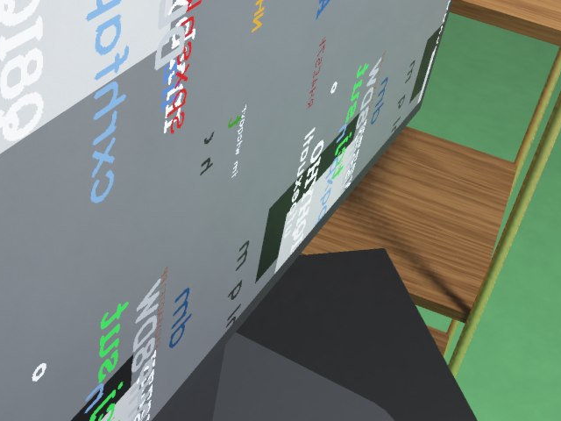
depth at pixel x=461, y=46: 109.7 in
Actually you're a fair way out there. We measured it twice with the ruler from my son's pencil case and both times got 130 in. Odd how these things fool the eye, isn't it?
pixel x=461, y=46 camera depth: 130 in
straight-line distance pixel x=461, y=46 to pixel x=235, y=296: 118.2 in
